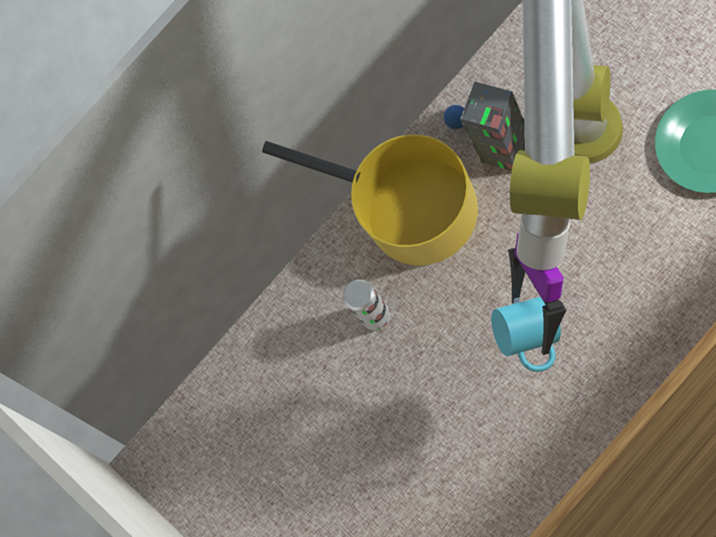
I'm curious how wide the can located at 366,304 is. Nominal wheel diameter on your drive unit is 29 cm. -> 5 cm
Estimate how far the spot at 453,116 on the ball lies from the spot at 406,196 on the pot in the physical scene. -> 16 cm
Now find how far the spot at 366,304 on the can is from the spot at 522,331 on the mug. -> 33 cm
